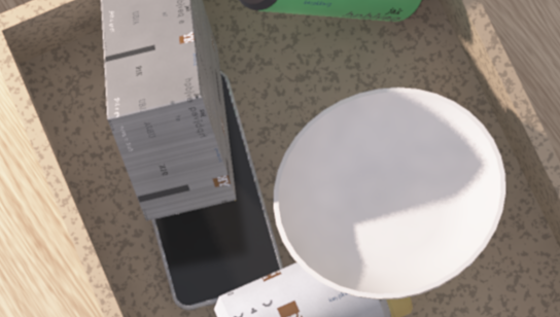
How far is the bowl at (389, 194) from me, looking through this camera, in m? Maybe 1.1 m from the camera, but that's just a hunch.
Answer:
About 1.28 m
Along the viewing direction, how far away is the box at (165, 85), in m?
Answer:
About 1.21 m
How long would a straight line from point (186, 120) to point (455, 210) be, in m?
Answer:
About 0.19 m
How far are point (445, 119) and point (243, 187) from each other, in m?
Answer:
About 0.15 m
